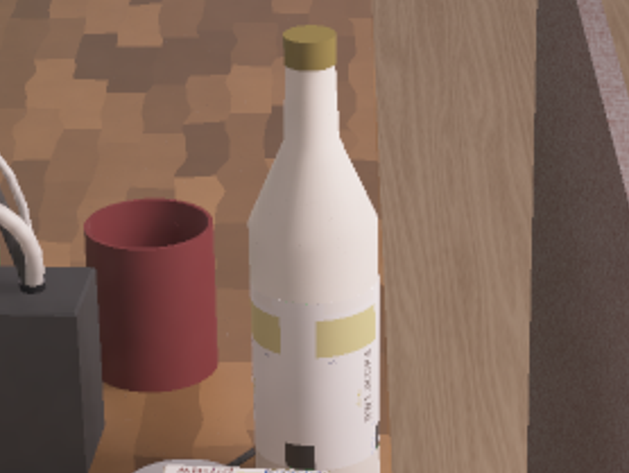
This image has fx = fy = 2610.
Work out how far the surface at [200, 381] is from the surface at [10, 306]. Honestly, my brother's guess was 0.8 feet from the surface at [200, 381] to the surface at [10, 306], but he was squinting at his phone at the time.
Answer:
In the real scene, the surface at [200, 381] and the surface at [10, 306] are separated by 0.7 feet, point to point.
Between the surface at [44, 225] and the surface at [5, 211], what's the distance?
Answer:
Going straight from the surface at [44, 225] to the surface at [5, 211] covers 1.4 feet.
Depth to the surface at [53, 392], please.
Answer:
Relative to the camera, the surface at [53, 392] sits at a depth of 5.3 feet.
